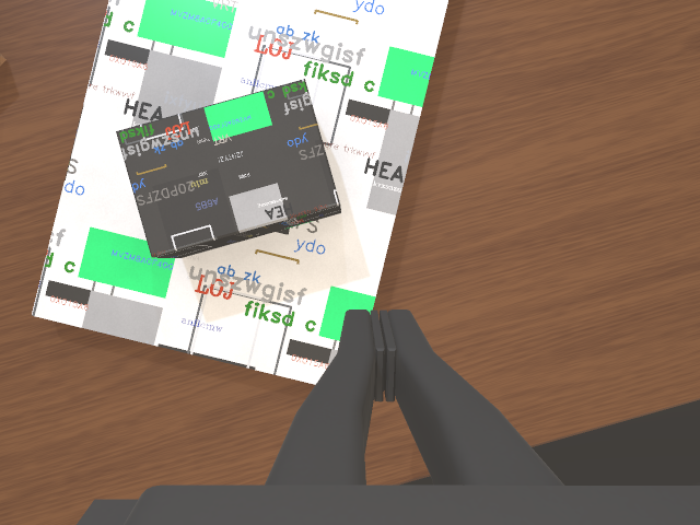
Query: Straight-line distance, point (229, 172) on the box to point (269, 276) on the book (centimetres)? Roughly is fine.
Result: 5 centimetres.
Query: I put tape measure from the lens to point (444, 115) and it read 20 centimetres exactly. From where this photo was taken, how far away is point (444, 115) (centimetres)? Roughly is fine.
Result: 20 centimetres.
